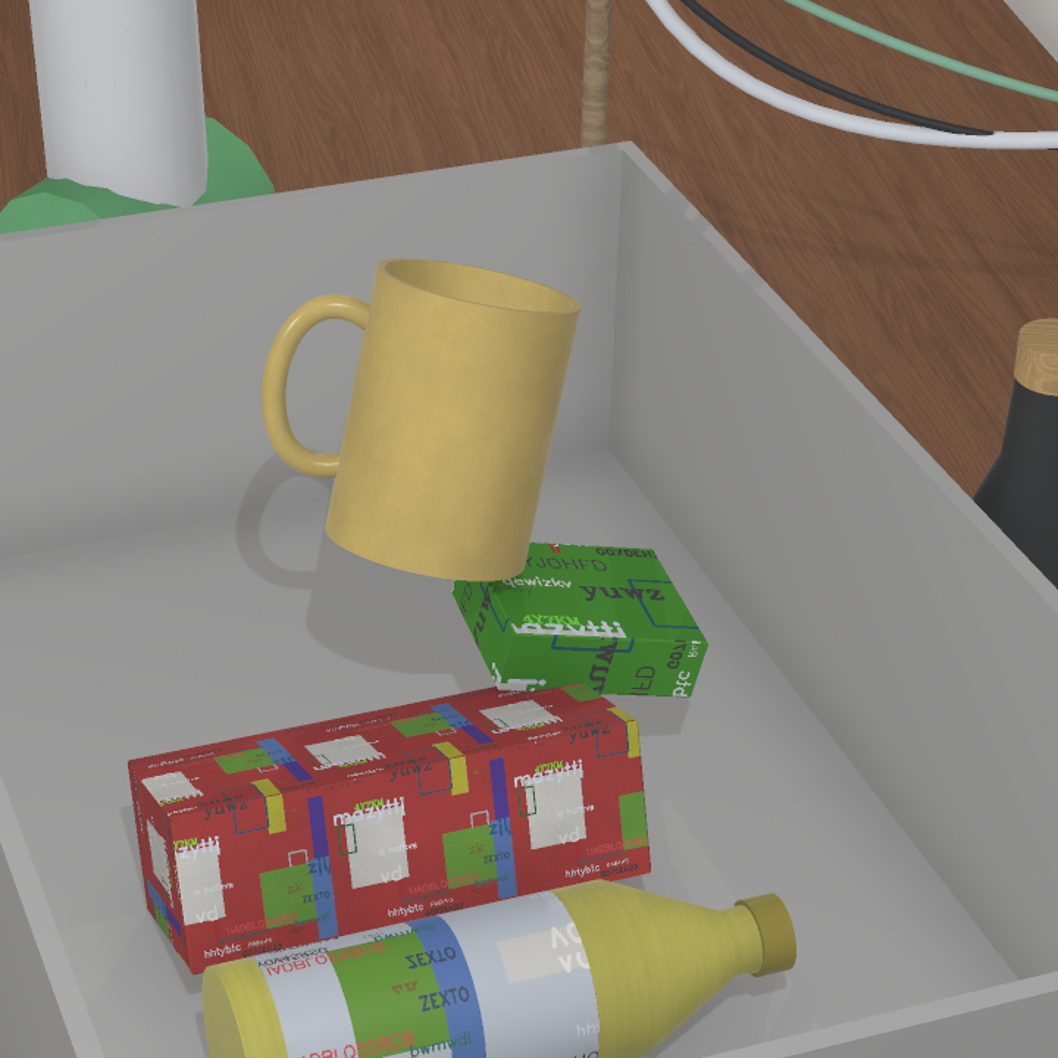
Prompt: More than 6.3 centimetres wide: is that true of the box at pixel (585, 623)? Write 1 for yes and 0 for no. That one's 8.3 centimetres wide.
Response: 1

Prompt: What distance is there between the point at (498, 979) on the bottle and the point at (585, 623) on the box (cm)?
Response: 16.5 centimetres

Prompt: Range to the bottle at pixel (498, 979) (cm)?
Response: 89.1 centimetres

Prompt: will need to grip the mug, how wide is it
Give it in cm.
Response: 10.2 centimetres

